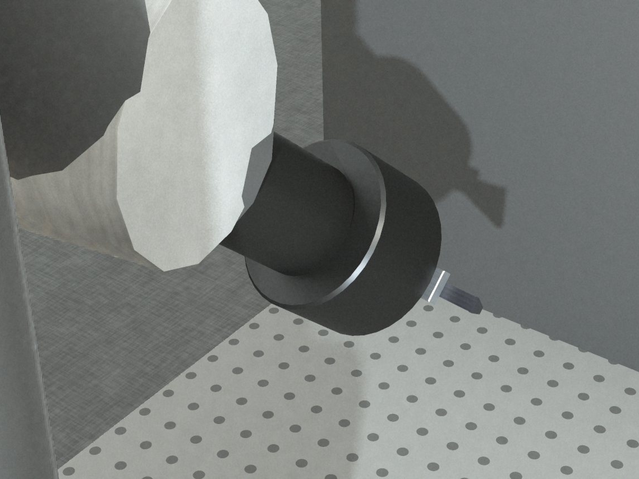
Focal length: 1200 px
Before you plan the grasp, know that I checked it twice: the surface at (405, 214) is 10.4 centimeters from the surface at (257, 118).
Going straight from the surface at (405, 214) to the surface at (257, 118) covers 10.4 centimeters.
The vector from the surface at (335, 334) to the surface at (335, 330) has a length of 22.3 centimeters.
